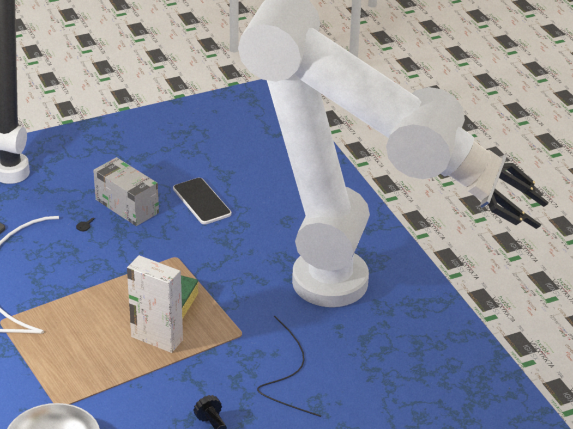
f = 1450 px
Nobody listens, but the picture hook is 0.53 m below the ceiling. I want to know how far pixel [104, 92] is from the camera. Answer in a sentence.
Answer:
The camera sees pixel [104, 92] at a depth of 4.37 m.
